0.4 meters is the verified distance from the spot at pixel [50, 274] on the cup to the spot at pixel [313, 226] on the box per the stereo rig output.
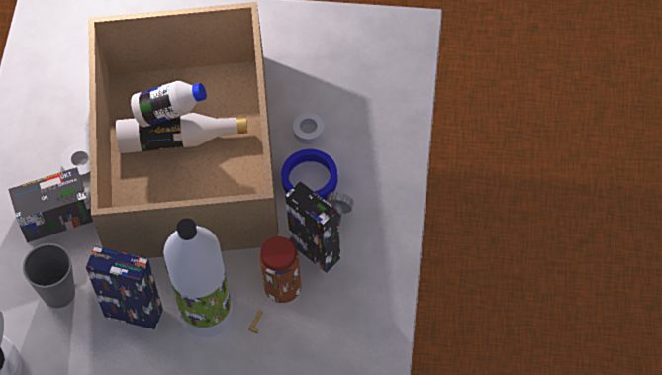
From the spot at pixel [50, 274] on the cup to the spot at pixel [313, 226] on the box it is 0.4 meters.
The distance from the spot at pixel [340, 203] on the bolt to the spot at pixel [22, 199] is 0.5 meters.
